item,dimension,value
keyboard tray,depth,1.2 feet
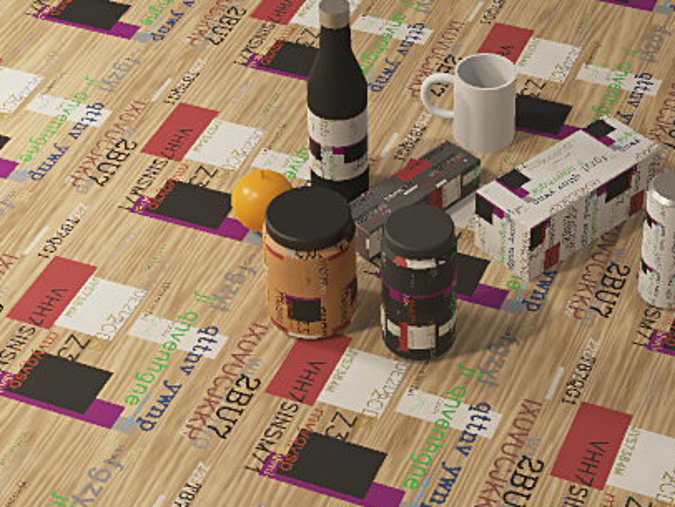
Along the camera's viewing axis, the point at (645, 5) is 7 feet out.
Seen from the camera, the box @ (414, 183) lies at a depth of 6 feet.
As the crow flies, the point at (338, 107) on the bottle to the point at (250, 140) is 0.7 feet.
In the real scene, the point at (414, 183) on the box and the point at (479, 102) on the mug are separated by 0.4 feet, point to point.
